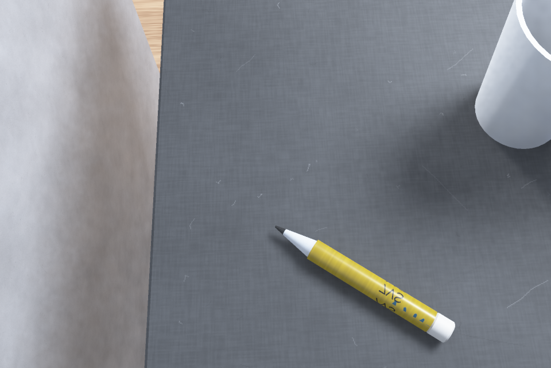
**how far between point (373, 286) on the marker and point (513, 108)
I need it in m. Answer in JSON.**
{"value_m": 0.135}

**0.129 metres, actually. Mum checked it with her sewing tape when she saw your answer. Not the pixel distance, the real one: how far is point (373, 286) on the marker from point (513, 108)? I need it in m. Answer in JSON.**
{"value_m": 0.129}

